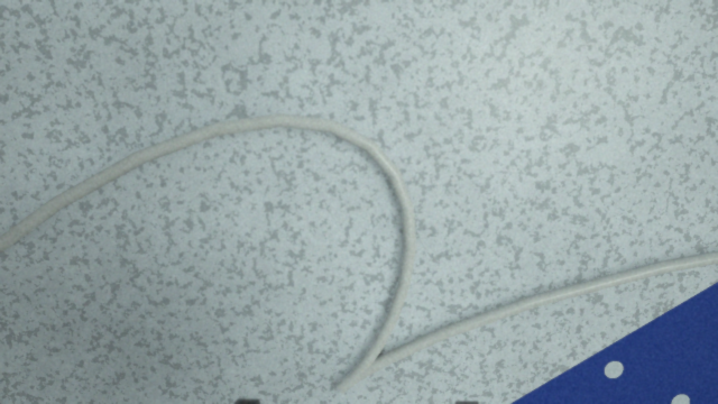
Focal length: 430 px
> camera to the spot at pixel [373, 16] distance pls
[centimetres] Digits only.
15.7
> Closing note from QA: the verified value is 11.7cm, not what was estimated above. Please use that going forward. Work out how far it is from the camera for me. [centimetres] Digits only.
11.7
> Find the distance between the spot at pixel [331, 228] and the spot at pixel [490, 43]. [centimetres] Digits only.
6.9
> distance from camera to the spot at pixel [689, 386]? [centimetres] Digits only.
14.4
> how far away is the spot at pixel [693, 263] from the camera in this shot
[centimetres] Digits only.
13.1
